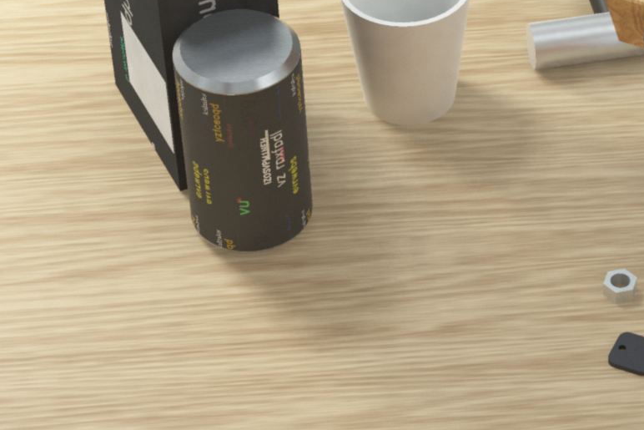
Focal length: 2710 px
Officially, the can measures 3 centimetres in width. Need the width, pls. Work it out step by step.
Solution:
Actual size = 3.0 cm (your figure)
So the width is 3.0 cm.
